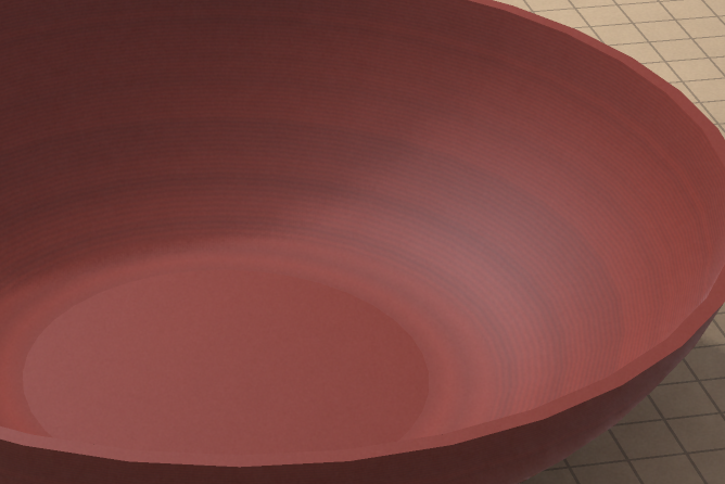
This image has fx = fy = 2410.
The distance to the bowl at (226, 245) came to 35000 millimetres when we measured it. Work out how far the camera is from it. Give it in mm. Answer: About 492 millimetres, going by the photo. Is 35000 millimetres a typo?
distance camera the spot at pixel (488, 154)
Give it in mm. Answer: Approx. 491 millimetres
